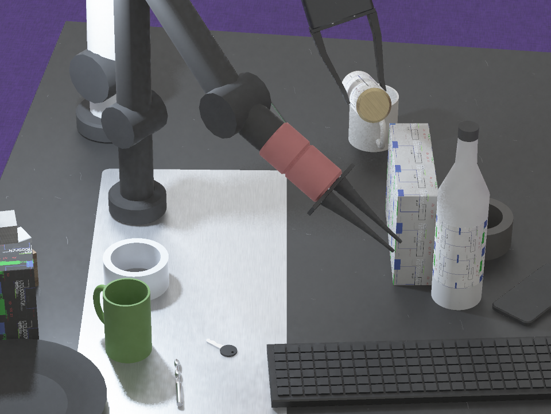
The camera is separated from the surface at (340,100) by 3.5 m.
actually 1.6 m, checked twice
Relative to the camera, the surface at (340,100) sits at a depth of 1.6 m.
